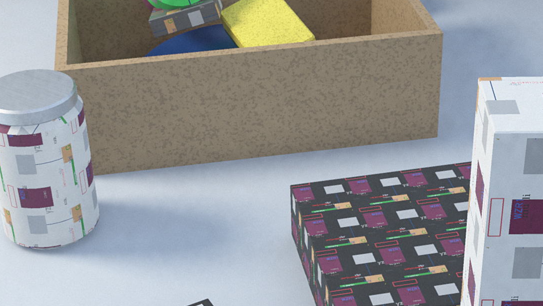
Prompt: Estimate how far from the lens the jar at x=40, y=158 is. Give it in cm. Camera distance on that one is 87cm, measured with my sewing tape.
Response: 87 centimeters.

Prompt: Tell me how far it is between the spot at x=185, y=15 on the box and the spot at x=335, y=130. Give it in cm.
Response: About 20.3 centimeters.

